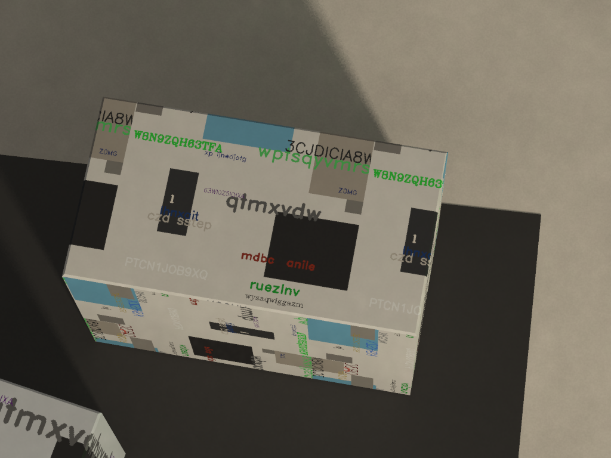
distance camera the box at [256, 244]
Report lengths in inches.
25.7 inches from the camera.
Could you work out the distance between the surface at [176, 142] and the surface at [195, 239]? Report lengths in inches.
I'd say 1.4 inches.
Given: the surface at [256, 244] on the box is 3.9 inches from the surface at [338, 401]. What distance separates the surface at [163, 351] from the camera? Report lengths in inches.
The camera is 28.7 inches from the surface at [163, 351].
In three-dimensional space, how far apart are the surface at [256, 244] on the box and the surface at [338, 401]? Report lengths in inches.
It comes to 3.9 inches.
